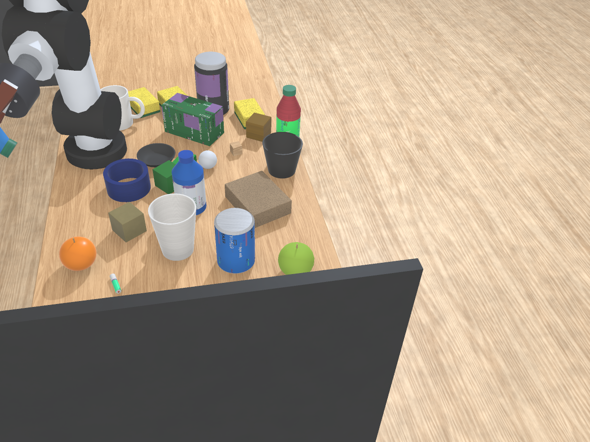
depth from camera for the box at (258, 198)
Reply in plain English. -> Close to 47.6 in.
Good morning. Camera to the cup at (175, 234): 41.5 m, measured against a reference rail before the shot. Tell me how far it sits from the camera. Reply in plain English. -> 41.5 m can't be right. It looks like about 41.5 in.
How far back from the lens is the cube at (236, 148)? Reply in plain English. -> About 53.9 in from the camera.
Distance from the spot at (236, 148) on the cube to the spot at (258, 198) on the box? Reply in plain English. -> The distance is about 8.4 in.
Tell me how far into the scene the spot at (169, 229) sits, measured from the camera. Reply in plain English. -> I'd say 41.1 in.
